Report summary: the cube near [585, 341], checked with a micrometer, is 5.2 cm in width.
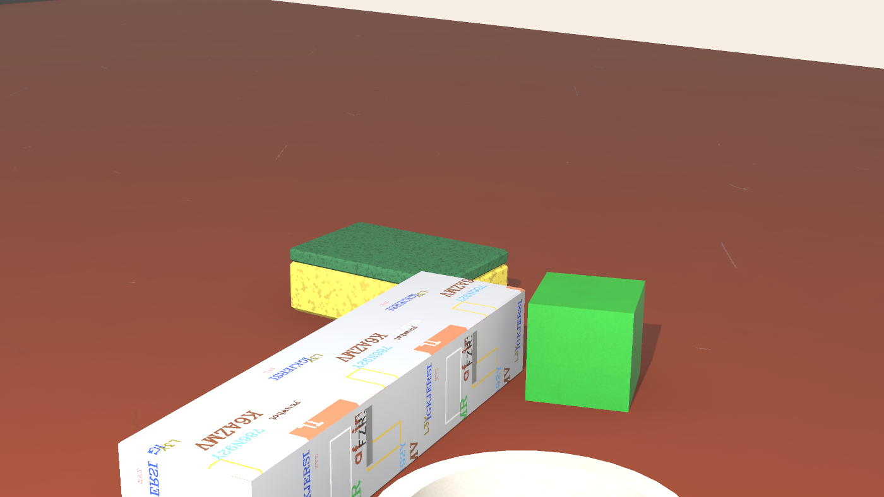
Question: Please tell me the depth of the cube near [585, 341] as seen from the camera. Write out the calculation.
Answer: Real span: about 5.2 cm (from the question)
Endpoints: (527, 336), (640, 346)
Apparent span = sqrt((640 - 527)^2 + (346 - 336)^2) = 113 px
Focal length: about 1230 px
Depth = focal length * real span / apparent span = 1230 * 5.2 / 113 = 56.6 cm
